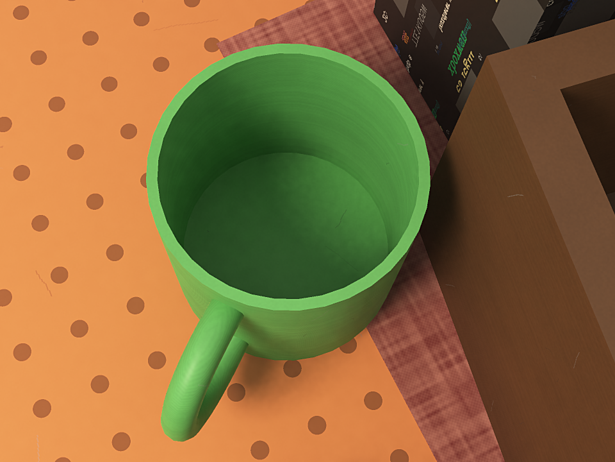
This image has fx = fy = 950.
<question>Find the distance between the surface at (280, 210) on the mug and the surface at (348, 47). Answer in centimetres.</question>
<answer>6.9 cm</answer>
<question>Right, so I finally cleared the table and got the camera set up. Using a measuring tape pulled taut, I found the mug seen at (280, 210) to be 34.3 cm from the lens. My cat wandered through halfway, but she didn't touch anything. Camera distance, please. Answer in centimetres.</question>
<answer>34.3 cm</answer>
